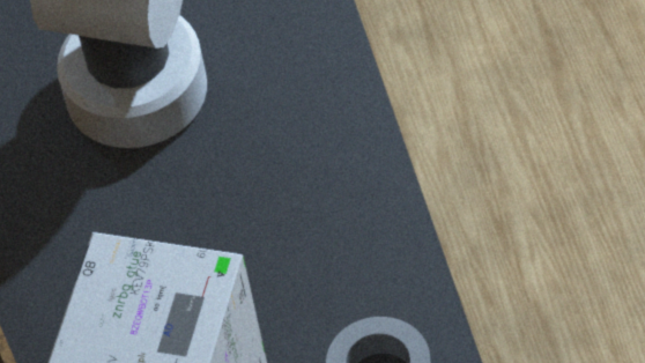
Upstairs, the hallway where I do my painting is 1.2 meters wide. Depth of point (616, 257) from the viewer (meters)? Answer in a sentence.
The scene depth at point (616, 257) is 2.18 meters.
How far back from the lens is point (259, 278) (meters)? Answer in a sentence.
The camera sees point (259, 278) at a depth of 1.45 meters.
